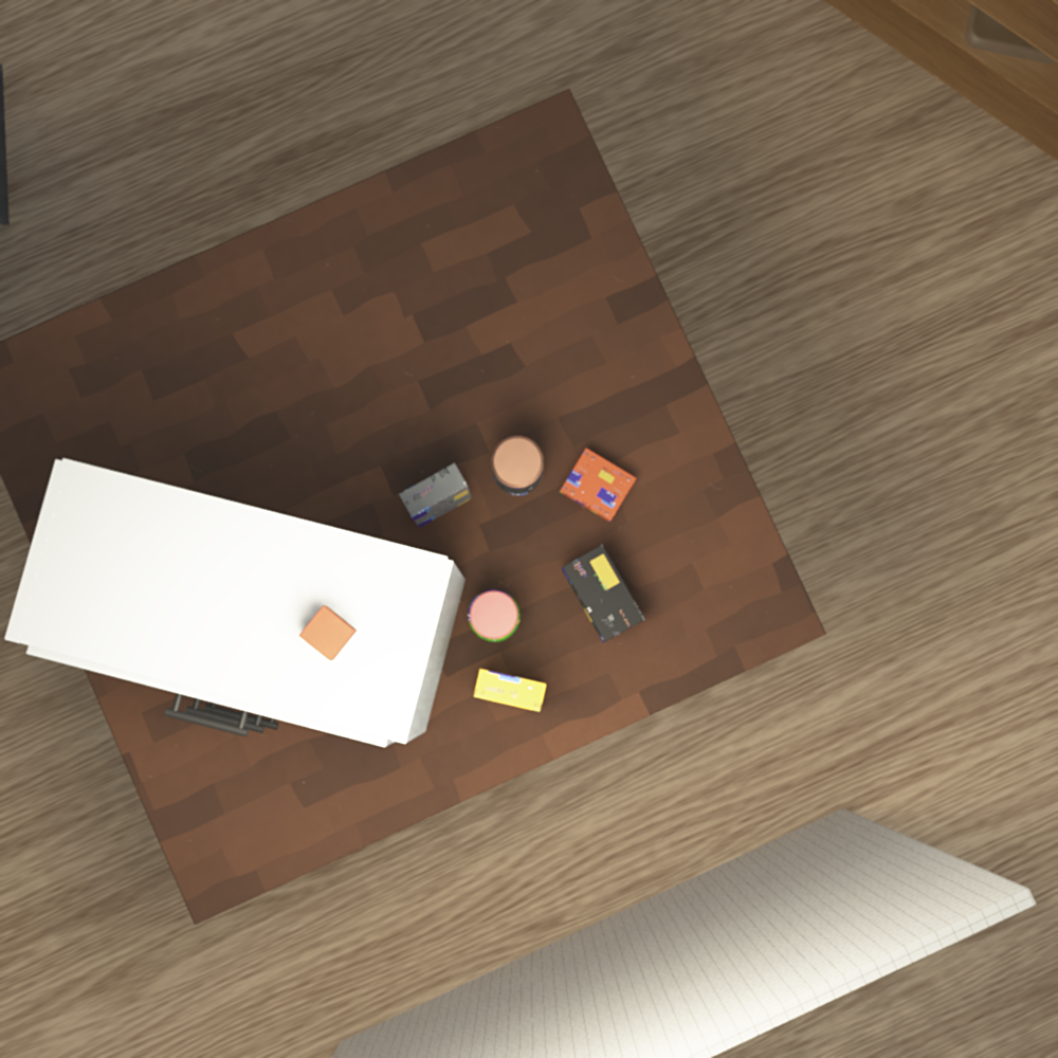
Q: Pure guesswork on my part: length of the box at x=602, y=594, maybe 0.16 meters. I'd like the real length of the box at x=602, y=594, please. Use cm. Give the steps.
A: Distance from the camera: about 236.0 cm
Opposite edges: (581, 557), (623, 630)
Apparent size = sqrt((623 - 581)^2 + (630 - 557)^2) = 84 px
Focal length: about 1660 px
Real size = distance from the camera * apparent size / focal length = 236.0 * 84 / 1660 = 11.9 cm
